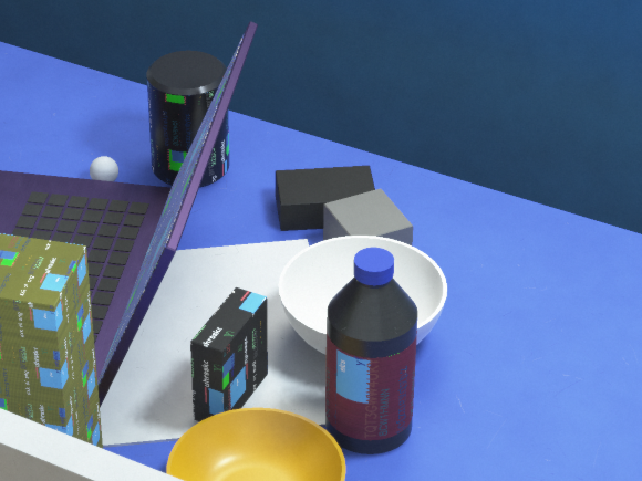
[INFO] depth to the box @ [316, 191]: 5.7 feet
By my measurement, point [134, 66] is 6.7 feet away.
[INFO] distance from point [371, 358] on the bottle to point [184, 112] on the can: 1.2 feet
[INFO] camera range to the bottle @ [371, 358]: 4.4 feet
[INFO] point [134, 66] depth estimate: 6.7 feet
